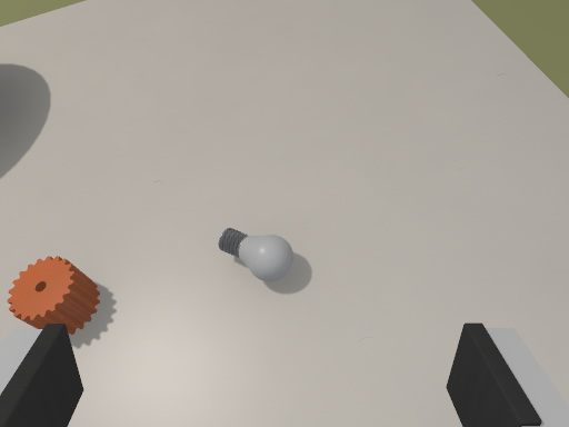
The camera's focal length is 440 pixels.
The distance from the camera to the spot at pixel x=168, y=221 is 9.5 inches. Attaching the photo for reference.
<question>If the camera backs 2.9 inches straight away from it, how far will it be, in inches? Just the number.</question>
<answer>12.4</answer>
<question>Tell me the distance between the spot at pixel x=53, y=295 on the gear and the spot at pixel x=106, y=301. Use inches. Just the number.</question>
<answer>1.1</answer>
